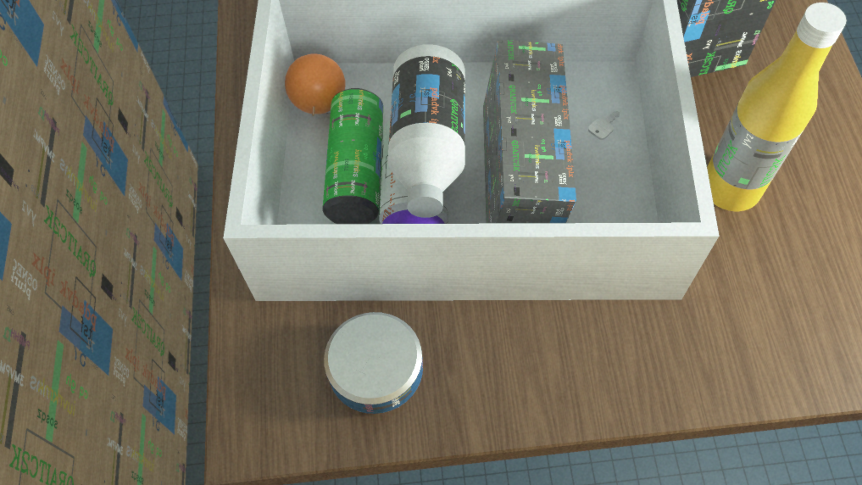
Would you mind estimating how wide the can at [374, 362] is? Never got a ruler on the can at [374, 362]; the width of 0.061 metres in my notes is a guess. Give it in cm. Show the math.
Depth ≈ 68.9 cm
Opposite edges: (326, 369), (421, 356)
Size in pixels = √((421 − 326)² + (369 − 356)²) = 96 px
Focal length ≈ 800 px
Real size = depth × size in pixels ÷ focal length = 68.9 × 96 ÷ 800 = 8.3 cm
